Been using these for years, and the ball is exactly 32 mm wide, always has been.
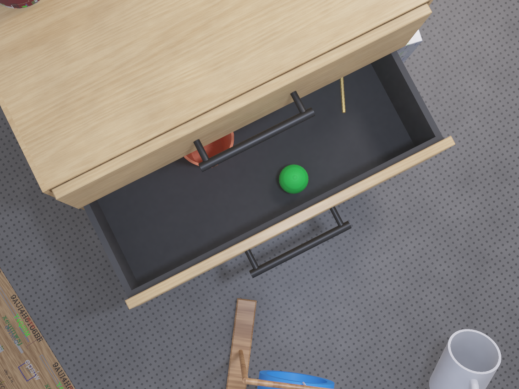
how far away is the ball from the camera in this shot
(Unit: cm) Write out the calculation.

Real span = 3.2 cm (as stated)
Edges: (283, 189), (303, 168)
Apparent span = sqrt((303 - 283)^2 + (189 - 168)^2) = 29 px
Focal length ≈ 810 px
Distance = focal length * real span / apparent span = 810 * 3.2 / 29 = 89.4 cm
